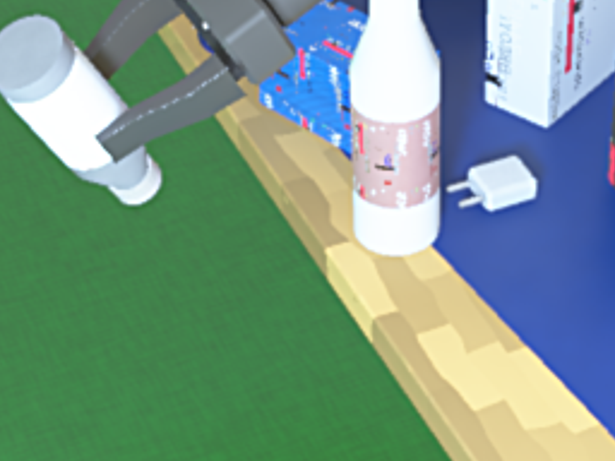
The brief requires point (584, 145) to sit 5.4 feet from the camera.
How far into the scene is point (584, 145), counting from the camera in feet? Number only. 5
